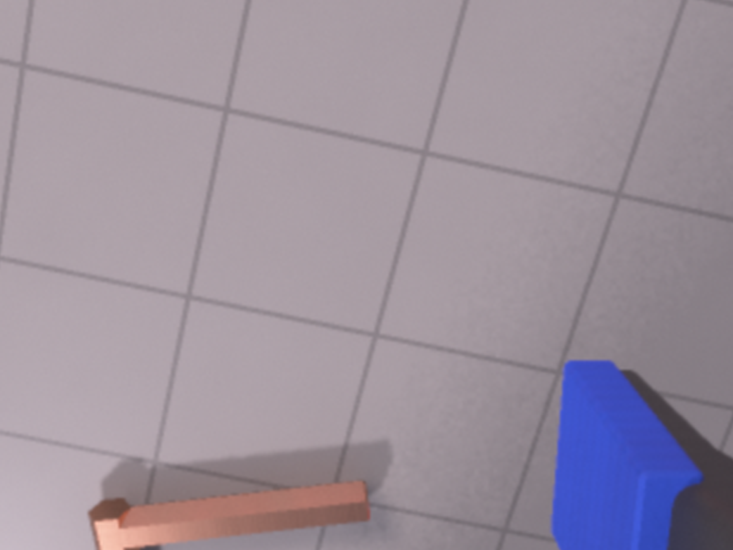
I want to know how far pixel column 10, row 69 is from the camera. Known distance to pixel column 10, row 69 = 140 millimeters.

Based on your figure, 140 millimeters.

